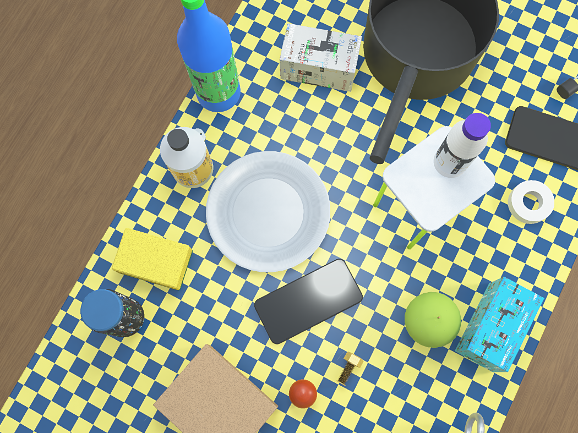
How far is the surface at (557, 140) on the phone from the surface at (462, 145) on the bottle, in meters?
~0.371 m
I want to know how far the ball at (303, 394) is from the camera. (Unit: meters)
~0.962 m
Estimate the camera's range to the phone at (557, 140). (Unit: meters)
~1.084 m
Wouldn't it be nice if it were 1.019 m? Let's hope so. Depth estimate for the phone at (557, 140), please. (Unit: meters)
~1.084 m
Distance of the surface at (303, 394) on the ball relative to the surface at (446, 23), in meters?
~0.669 m
